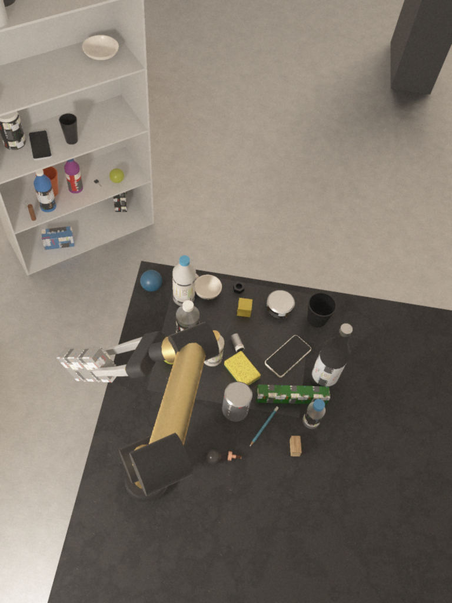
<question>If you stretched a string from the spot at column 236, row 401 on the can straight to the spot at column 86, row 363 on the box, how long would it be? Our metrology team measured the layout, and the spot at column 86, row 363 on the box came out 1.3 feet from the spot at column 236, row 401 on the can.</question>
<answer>1.3 feet</answer>
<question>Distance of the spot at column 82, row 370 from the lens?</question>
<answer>around 5.2 feet</answer>
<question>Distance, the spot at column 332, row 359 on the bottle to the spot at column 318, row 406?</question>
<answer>around 0.4 feet</answer>
